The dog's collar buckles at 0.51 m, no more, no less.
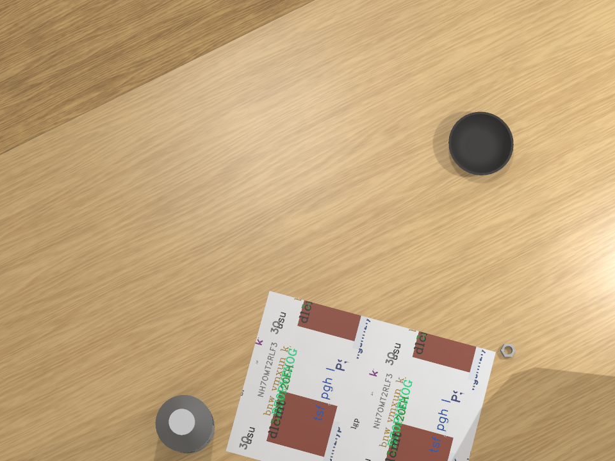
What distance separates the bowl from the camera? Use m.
2.1 m
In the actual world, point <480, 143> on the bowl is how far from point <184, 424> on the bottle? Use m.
0.5 m
